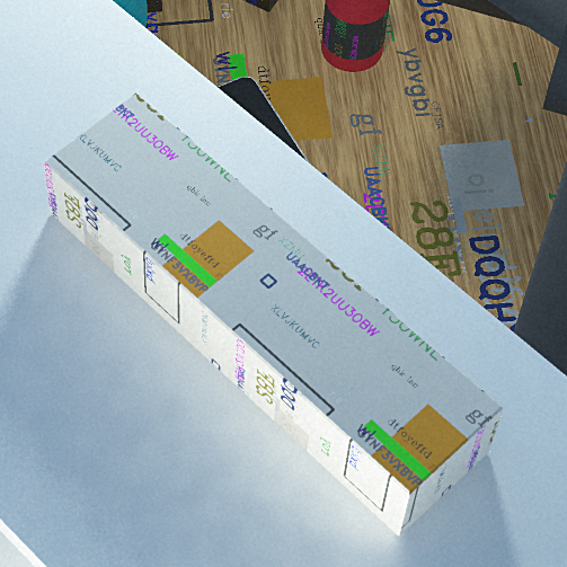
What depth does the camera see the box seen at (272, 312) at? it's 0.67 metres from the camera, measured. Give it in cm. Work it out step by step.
Distance from the camera = 67.0 cm (your figure)
No estimate is needed, so the answer is 67.0 cm.
